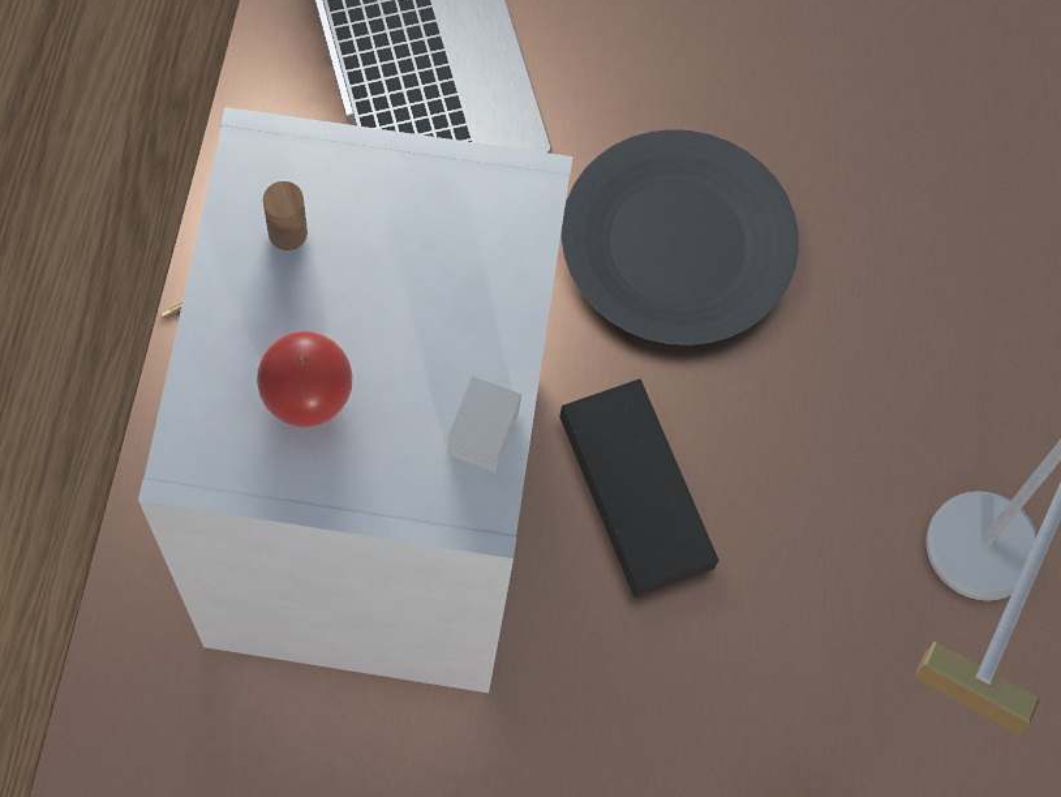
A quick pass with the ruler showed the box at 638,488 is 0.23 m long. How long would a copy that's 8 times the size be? 1.84 m
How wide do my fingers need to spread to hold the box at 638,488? 0.1 m
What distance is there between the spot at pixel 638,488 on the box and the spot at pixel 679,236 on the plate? 0.33 m
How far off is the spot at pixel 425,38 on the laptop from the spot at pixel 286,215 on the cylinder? 0.8 m
